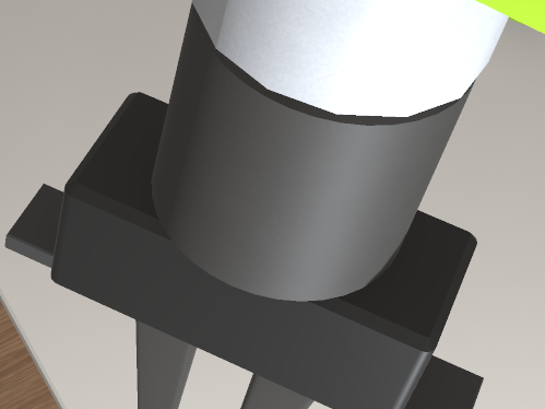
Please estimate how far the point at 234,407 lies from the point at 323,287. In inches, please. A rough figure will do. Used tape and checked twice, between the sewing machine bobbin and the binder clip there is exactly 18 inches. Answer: 20 inches
